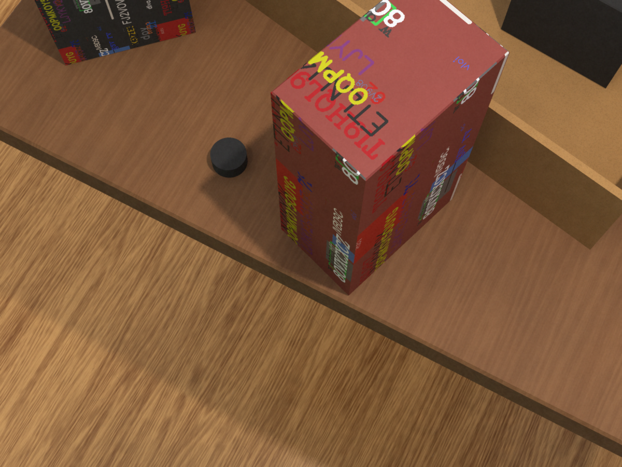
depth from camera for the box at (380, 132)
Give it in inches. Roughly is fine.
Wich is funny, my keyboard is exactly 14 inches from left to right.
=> Roughly 16 inches.
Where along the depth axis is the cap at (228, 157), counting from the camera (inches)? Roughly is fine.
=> Roughly 23 inches.
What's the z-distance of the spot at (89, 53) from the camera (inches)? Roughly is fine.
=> Roughly 24 inches.
